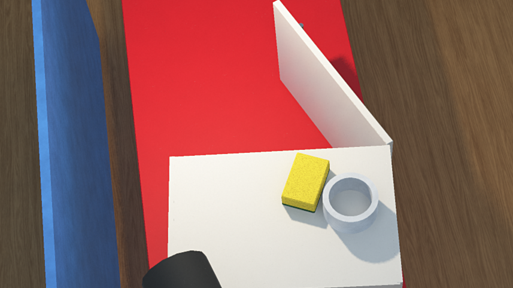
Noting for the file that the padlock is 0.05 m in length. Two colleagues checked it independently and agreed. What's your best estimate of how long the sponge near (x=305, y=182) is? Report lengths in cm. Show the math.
Distance from the camera: about 192.8 cm
Edges: (297, 208), (314, 157)
Apparent size = sqrt((314 - 297)^2 + (208 - 157)^2) = 54 px
Focal length: about 1090 px
Actual size = distance from the camera * apparent size / focal length = 192.8 * 54 / 1090 = 9.6 cm
